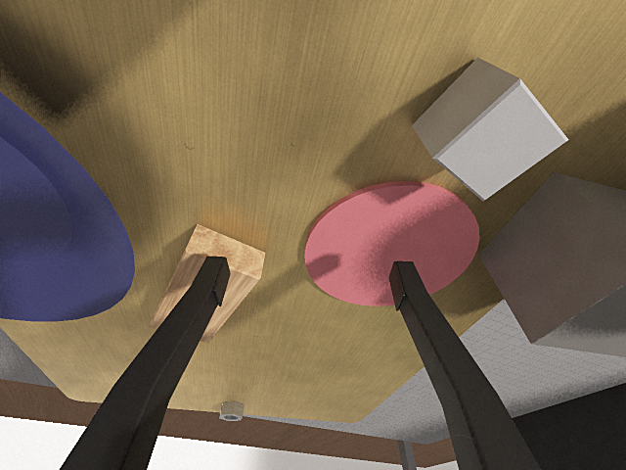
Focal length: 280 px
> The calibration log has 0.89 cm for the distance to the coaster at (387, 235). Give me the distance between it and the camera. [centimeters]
About 15.3 cm, going by the photo. Is 0.89 cm a typo?
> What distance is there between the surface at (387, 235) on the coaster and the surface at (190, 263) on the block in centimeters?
Roughly 10.4 cm.
